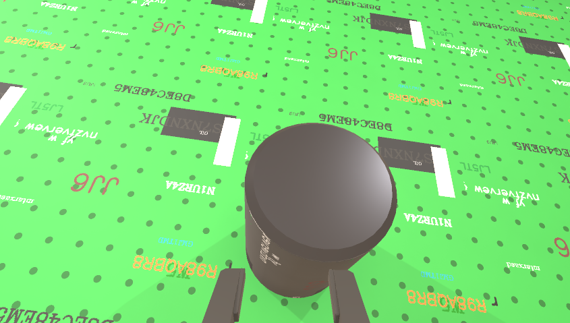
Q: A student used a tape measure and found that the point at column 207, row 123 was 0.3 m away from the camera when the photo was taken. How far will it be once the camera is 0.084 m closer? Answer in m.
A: Going by the figure you gave, it's 0.216 m.
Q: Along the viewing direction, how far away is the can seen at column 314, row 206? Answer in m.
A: The camera is 0.144 m from the can seen at column 314, row 206.
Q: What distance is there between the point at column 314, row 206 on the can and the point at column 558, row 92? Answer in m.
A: Straight line: 0.396 m.
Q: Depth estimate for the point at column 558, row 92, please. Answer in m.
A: 0.373 m.
